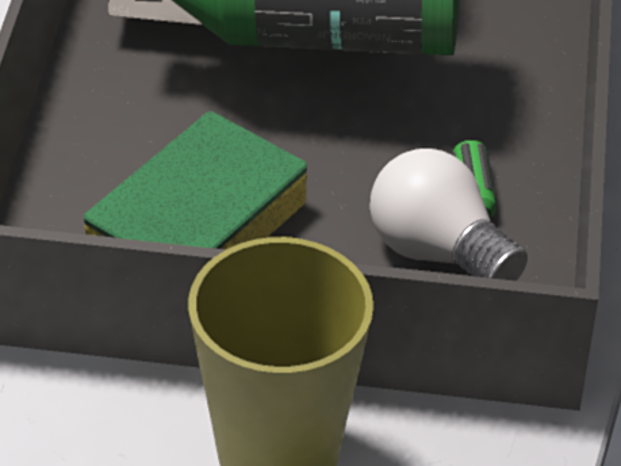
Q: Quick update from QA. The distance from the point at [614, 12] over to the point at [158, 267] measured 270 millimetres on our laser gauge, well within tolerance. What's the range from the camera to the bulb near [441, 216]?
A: 773 millimetres
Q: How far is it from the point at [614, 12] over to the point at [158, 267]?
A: 270 millimetres
